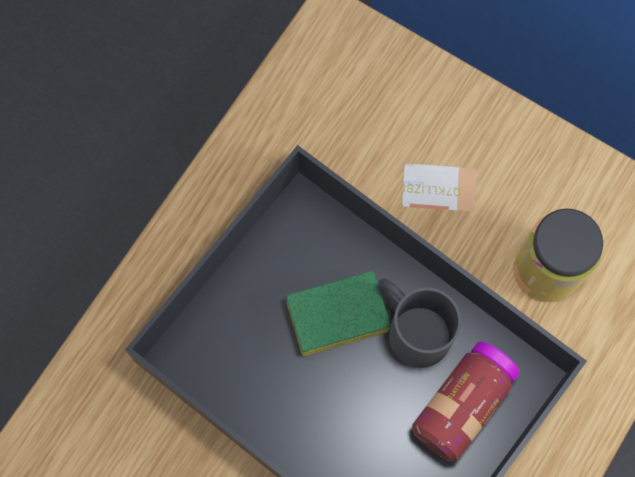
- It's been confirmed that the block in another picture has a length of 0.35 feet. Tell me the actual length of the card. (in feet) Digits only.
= 0.3
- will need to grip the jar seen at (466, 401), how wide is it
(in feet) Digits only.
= 0.2
